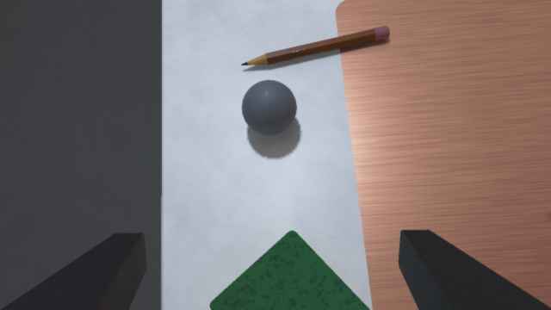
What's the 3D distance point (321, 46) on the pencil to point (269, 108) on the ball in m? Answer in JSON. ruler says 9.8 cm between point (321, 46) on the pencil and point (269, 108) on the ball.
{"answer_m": 0.098}
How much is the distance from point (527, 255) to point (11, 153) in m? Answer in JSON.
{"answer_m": 1.456}
